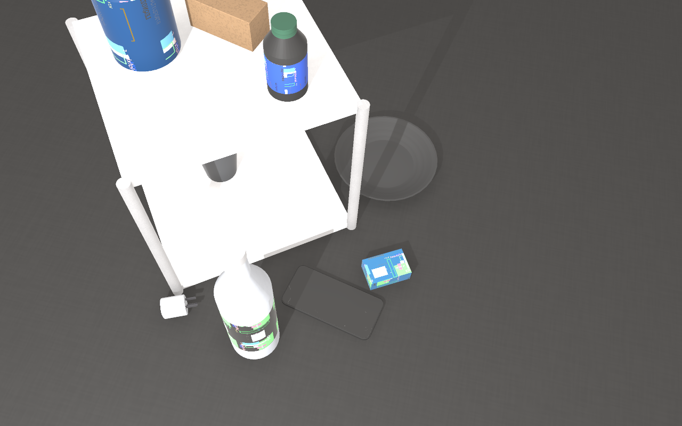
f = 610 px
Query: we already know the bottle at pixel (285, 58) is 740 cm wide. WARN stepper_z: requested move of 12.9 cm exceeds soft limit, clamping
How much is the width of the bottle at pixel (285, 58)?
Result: Roughly 5.1 cm. The 740 cm figure must have the wrong number or unit.
